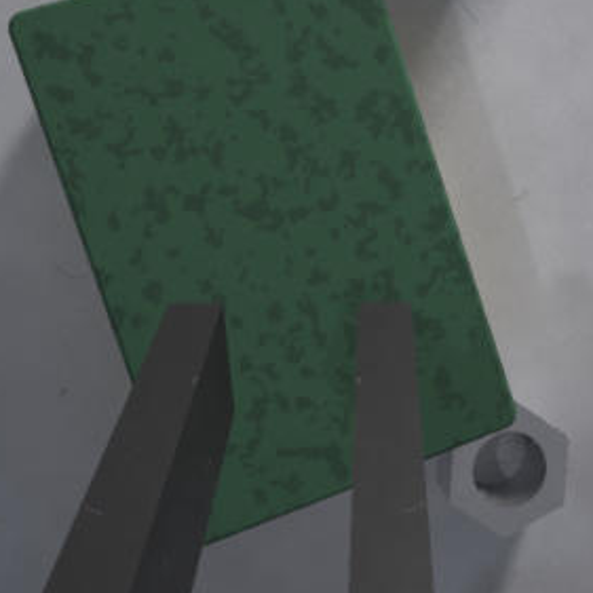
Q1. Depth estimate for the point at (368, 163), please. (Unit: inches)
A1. 5 in or so.

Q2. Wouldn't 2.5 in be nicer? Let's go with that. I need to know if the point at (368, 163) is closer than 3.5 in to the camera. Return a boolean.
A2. False

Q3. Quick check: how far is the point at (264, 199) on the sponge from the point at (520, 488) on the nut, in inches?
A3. ~3.6 in

